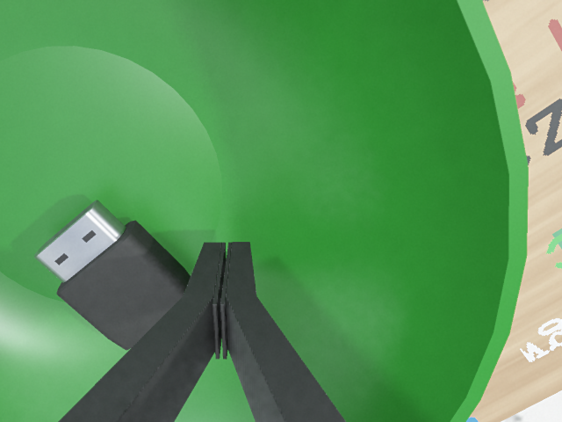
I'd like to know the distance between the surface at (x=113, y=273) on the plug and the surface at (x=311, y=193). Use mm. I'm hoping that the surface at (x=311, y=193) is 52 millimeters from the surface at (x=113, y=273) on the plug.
~54 millimetres.

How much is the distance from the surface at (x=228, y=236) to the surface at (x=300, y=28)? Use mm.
~60 millimetres.

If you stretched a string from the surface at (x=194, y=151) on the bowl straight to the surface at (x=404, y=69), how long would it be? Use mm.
~59 millimetres.

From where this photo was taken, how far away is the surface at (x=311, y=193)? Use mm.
~136 millimetres.

